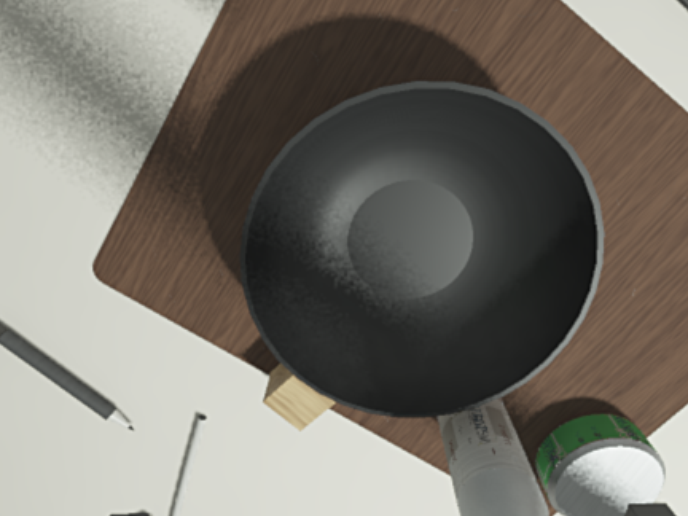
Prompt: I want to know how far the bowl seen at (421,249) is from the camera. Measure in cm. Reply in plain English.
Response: The camera is 32.5 cm from the bowl seen at (421,249).

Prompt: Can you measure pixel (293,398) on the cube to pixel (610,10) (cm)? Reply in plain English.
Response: approx 29.5 cm

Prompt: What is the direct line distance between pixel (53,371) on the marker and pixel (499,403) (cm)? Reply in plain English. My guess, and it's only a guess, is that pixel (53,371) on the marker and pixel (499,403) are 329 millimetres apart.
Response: Roughly 32 cm.

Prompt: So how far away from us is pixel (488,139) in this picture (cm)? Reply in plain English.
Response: Roughly 28 cm from the viewpoint.

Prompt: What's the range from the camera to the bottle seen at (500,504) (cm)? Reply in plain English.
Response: 26.6 cm from the camera.

